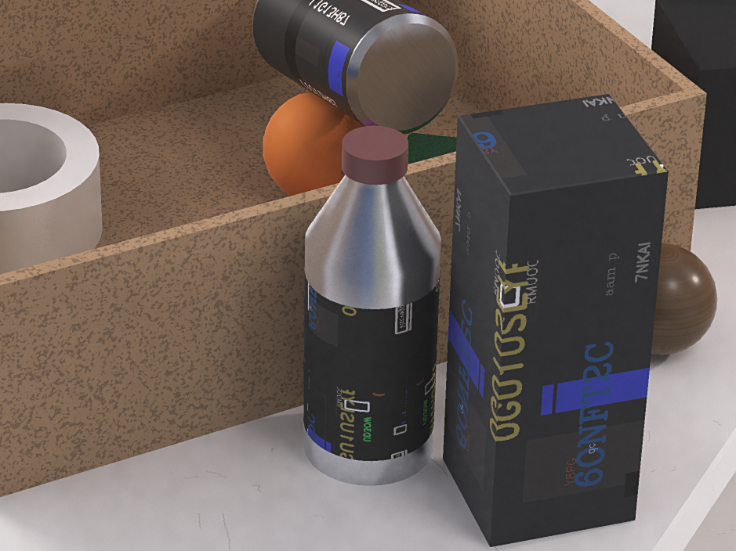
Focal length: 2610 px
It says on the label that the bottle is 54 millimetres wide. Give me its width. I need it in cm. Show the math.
Real size = 5.4 cm (from the question)
There's nothing to calculate: the width is 5.4 cm.
